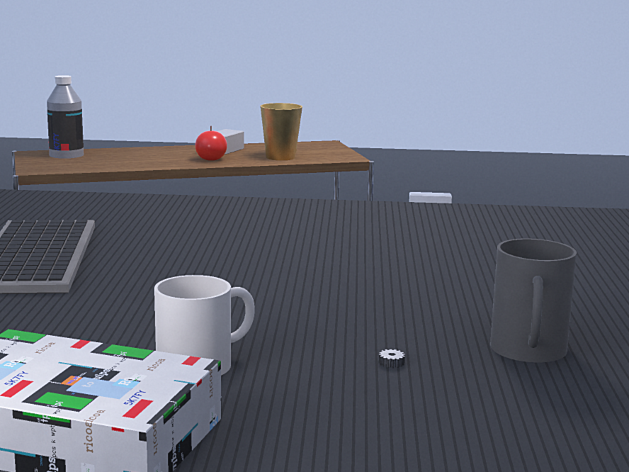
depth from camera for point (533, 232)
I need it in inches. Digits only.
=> 64
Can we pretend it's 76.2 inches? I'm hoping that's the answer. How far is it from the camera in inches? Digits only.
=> 64
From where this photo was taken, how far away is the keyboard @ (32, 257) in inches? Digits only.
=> 54.6
